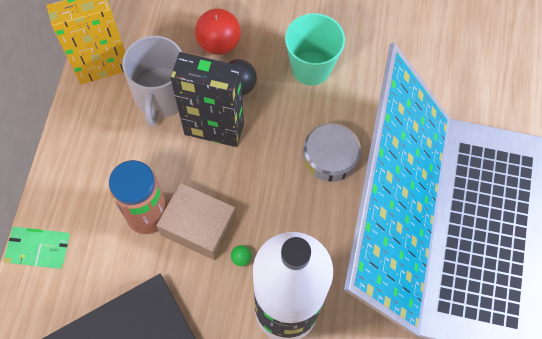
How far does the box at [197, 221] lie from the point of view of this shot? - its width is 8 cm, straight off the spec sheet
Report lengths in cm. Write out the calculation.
Real size = 8.0 cm (given)
Edge pixels: (166, 206), (227, 235)
Size in the image = sqrt((227 - 166)^2 + (235 - 206)^2) = 68 px
Focal length ≈ 700 px
Depth = focal length * real size / size in the image = 700 * 8.0 / 68 = 82.4 cm
